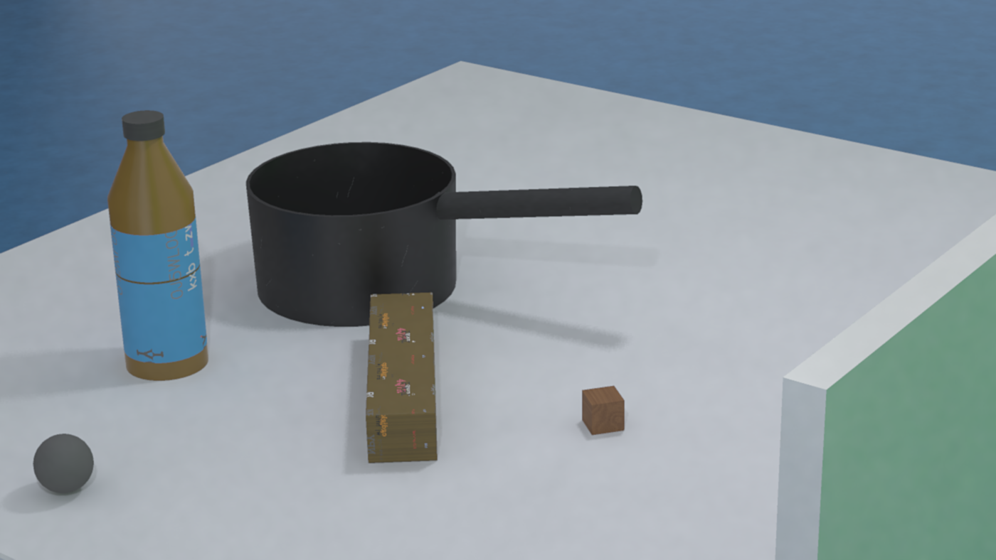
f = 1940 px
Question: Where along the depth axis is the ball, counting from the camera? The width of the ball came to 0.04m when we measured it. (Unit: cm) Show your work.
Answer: True size ≈ 4.0 cm (given)
Endpoints: (33, 463), (93, 463)
Apparent size = 93 - 33 = 60 px
Distance = focal length * true size / apparent size = 1940 * 4.0 / 60 = 129.3 cm
